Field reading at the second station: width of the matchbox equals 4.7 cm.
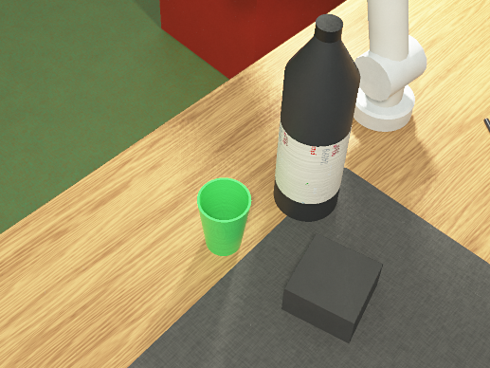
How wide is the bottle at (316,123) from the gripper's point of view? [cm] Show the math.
Distance ≈ 90.2 cm
Endpoints: (281, 114), (352, 121)
Size in pixels = sqrt((352 - 281)^2 + (121 - 114)^2) = 71 px
Focal length ≈ 770 px
True size = distance * size in pixels / focal length = 90.2 * 71 / 770 = 8.3 cm
